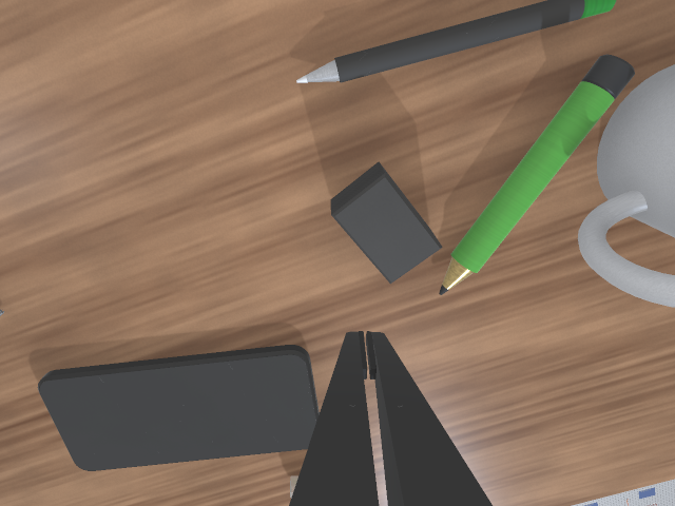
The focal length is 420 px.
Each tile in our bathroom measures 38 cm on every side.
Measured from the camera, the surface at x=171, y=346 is 23 cm away.
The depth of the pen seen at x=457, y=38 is 17 cm.
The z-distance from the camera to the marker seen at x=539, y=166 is 18 cm.
